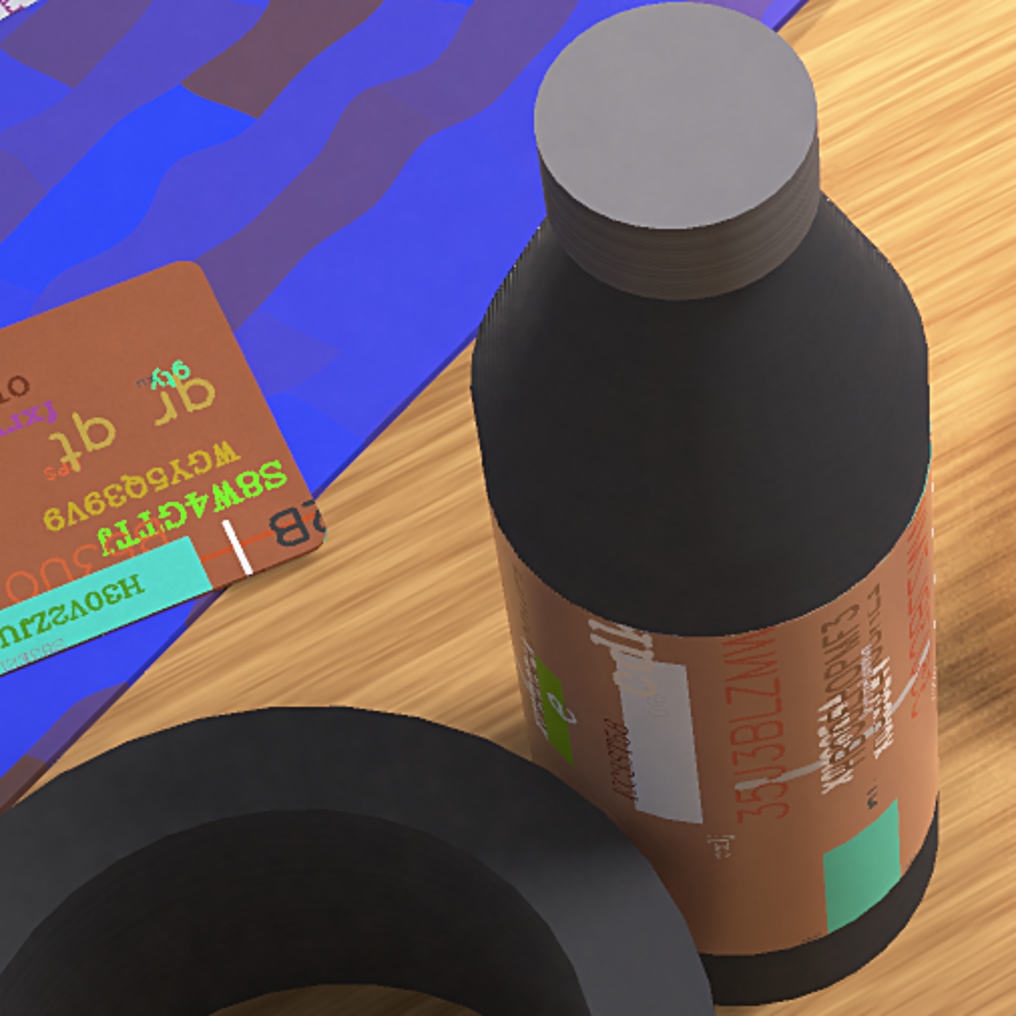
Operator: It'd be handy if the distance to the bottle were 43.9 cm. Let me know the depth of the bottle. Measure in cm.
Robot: approx. 52.4 cm
